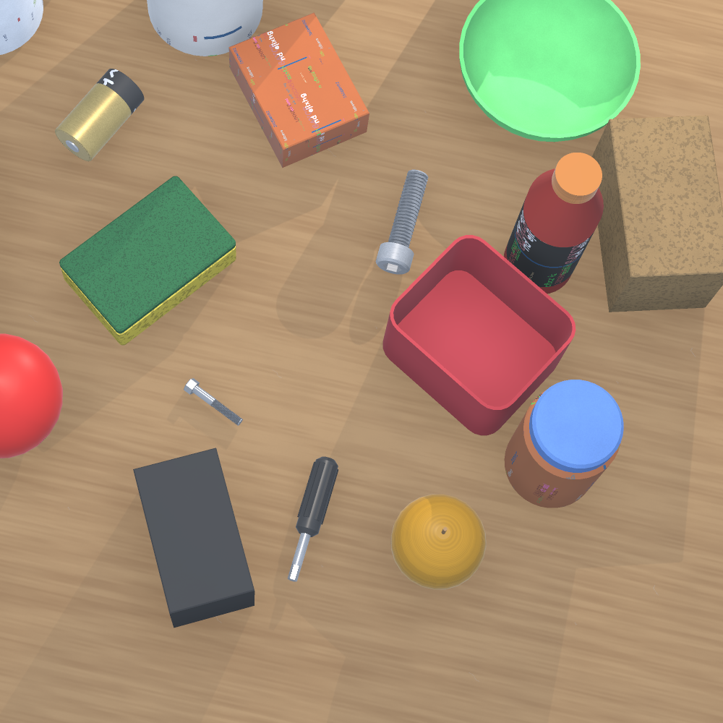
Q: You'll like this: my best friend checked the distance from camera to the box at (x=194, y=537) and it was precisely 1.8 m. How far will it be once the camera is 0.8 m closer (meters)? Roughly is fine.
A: 1 m.
